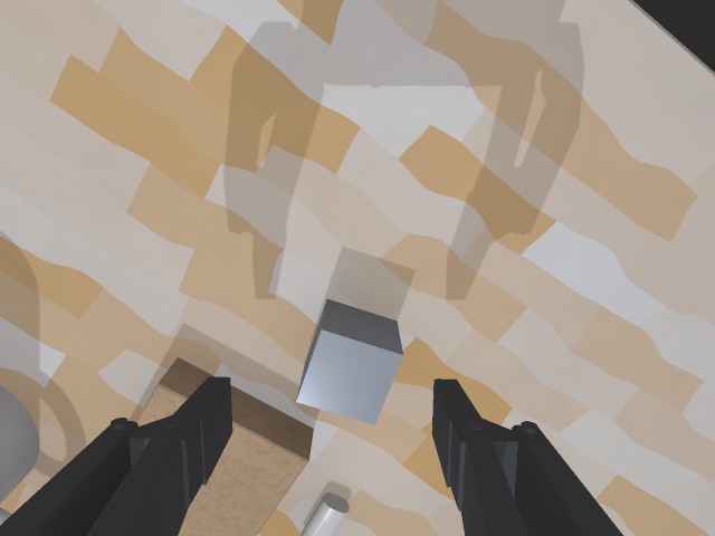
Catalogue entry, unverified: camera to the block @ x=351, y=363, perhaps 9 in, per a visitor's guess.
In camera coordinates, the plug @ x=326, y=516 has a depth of 10 in.
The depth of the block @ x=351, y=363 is 8 in.
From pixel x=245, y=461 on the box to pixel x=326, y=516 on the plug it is 2 in.
